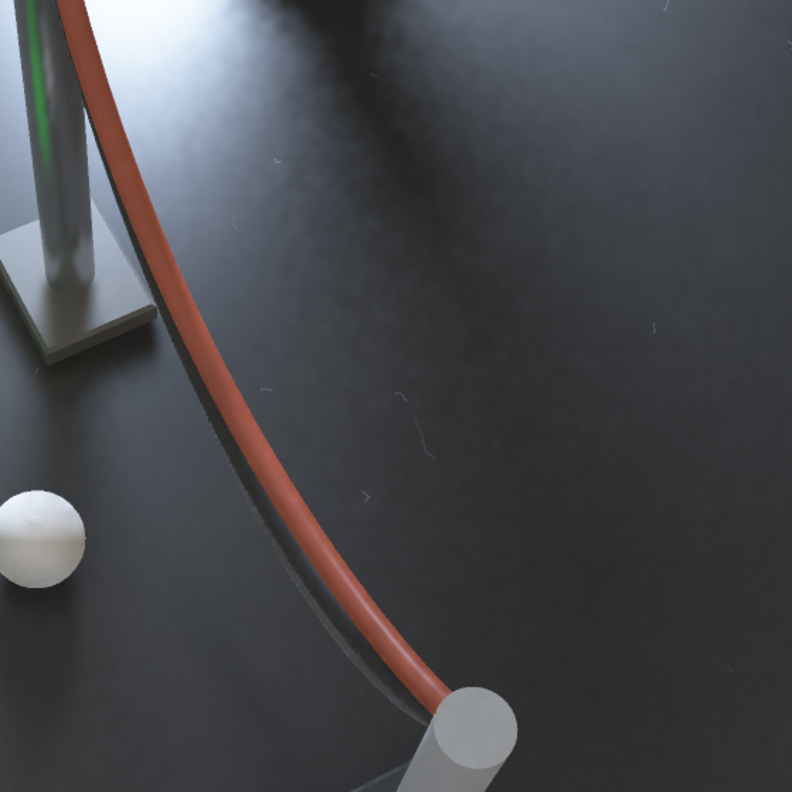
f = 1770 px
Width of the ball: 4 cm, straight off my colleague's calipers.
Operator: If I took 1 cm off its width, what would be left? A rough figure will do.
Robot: 3 cm
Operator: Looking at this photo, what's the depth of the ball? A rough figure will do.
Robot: 74 cm
